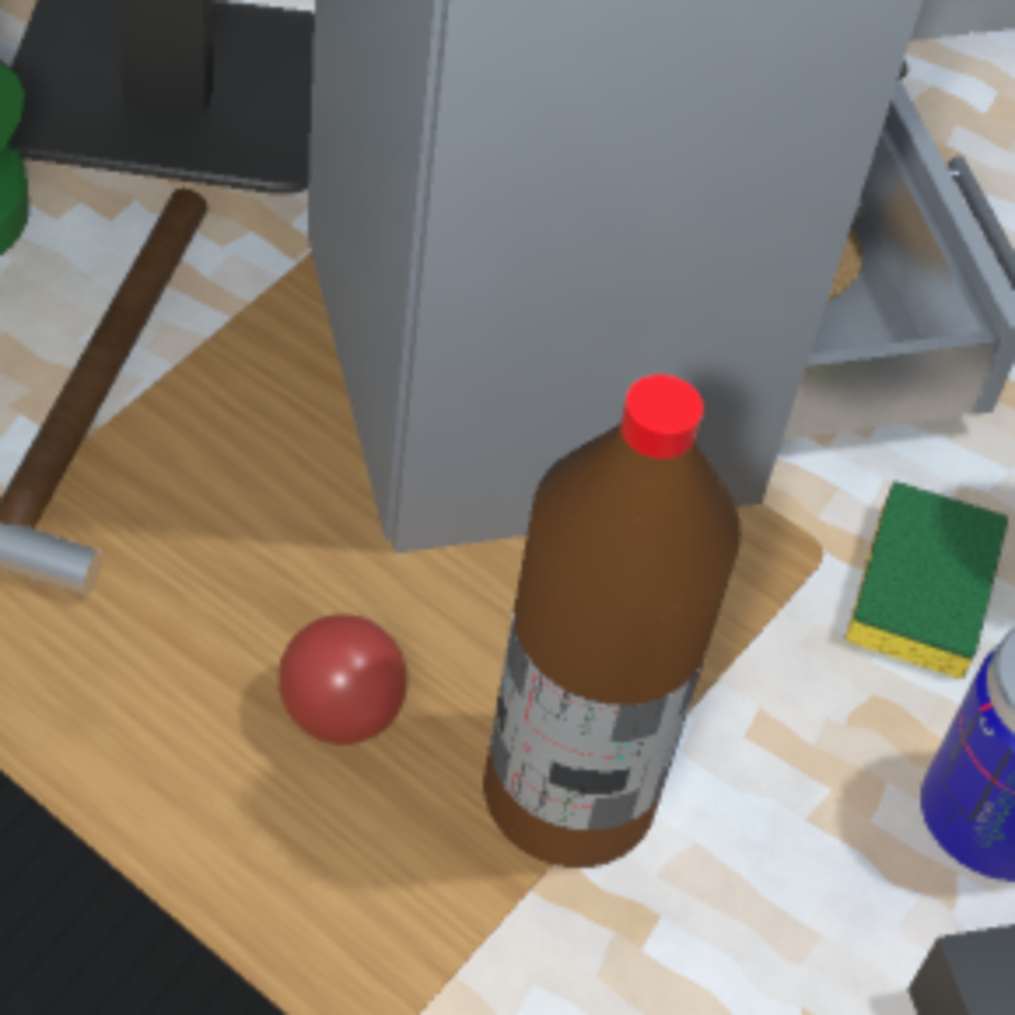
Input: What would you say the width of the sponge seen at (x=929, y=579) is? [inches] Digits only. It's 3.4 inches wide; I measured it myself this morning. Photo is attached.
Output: 3.4
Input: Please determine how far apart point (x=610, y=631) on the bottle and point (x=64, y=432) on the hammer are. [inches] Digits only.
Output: 22.1
